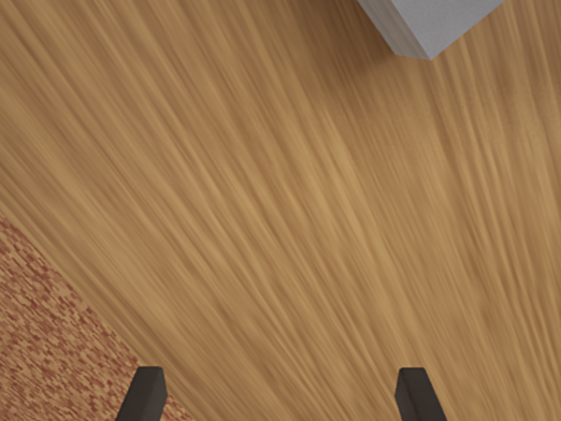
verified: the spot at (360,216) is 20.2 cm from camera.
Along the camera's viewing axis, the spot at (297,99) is 17.5 cm out.
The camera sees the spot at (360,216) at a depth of 20.2 cm.
